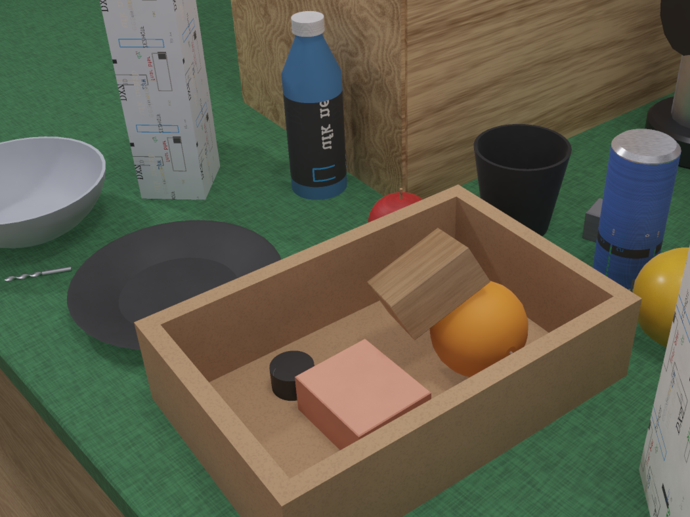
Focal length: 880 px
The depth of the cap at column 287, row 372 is 650 mm.
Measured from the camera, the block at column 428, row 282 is 610 mm away.
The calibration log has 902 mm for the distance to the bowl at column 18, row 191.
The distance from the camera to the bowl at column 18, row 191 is 902 mm.
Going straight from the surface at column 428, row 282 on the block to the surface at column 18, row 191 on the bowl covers 494 mm.
